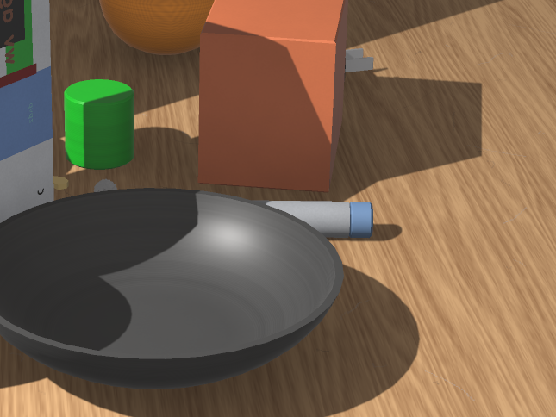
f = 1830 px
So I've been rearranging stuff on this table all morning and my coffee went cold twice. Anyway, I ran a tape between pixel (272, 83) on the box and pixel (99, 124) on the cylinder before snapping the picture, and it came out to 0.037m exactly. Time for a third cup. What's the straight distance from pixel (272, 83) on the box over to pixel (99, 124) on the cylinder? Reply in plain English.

Straight-line distance, pixel (272, 83) on the box to pixel (99, 124) on the cylinder: 0.037m.

